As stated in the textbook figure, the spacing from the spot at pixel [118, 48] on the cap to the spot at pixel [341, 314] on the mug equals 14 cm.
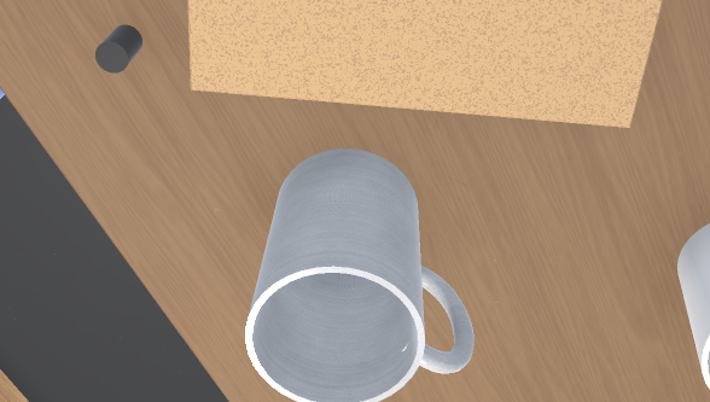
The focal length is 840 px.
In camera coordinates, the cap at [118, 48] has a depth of 33 cm.
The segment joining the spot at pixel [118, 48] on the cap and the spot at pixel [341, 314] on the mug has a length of 14 cm.
